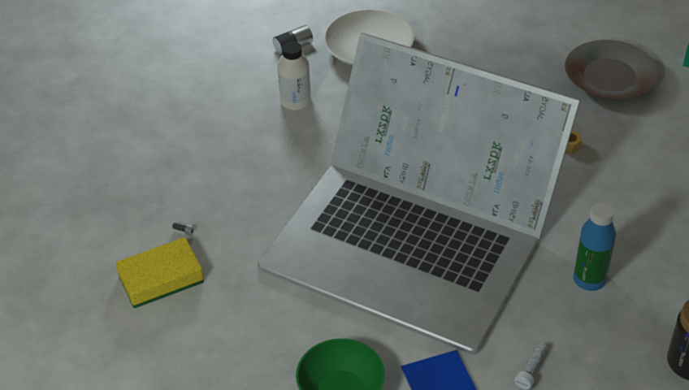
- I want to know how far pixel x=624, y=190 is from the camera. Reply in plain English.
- The range from the camera to pixel x=624, y=190 is 6 ft.
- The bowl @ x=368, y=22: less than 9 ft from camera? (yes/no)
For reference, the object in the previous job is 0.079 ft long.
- Yes
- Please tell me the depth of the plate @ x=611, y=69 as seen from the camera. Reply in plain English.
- The depth of the plate @ x=611, y=69 is 6 ft.
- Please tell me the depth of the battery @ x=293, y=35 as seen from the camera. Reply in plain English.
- The distance from the camera to the battery @ x=293, y=35 is 7 ft.
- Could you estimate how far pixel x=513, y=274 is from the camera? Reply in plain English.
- The camera sees pixel x=513, y=274 at a depth of 5 ft.
